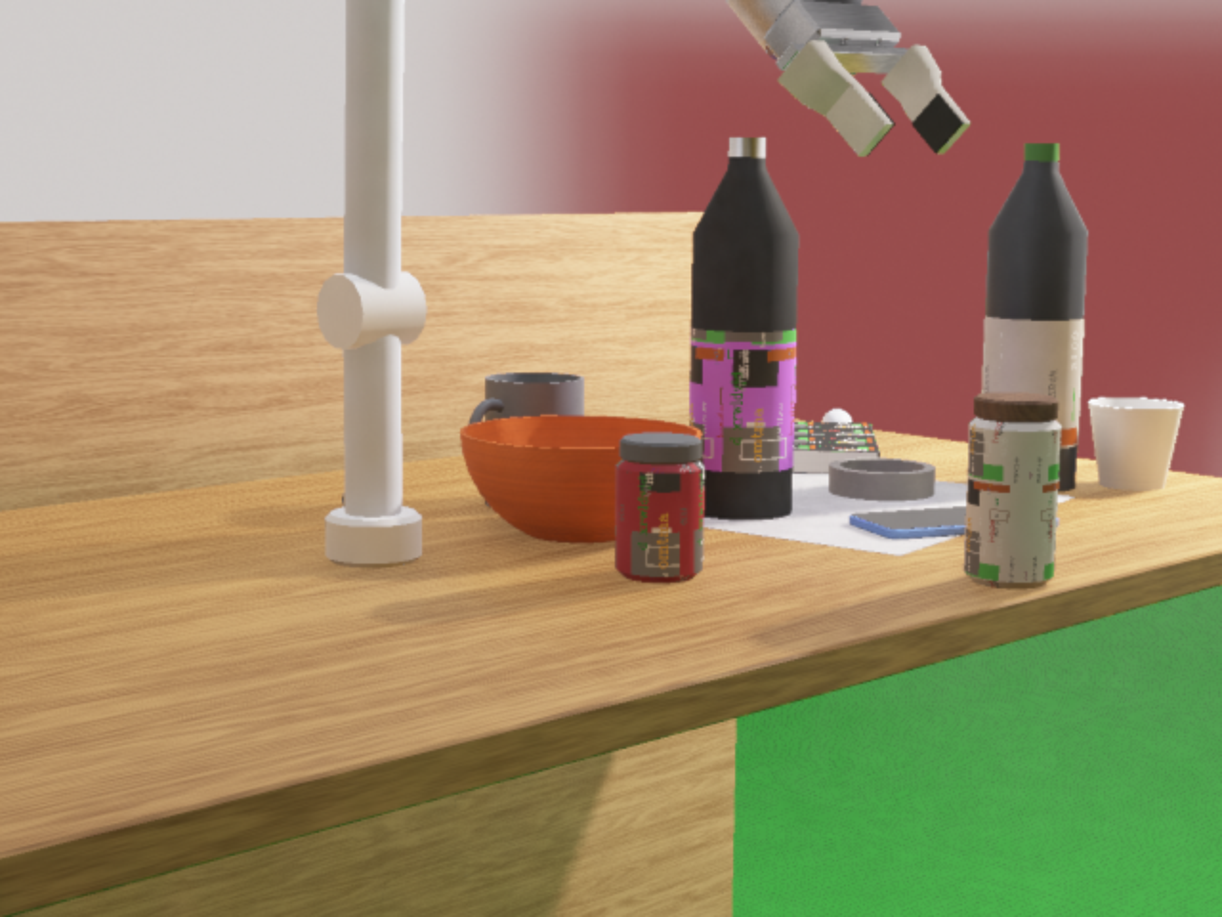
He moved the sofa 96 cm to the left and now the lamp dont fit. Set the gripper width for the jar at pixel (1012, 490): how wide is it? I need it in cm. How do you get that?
Distance from the camera ≈ 132.2 cm
Opposite edges: (966, 488), (1056, 491)
Size in pixels = √((1056 − 966)² + (491 − 488)²) = 90 px
Focal length ≈ 1910 px
True size = distance from the camera × size in pixels ÷ focal length = 132.2 × 90 ÷ 1910 = 6.2 cm
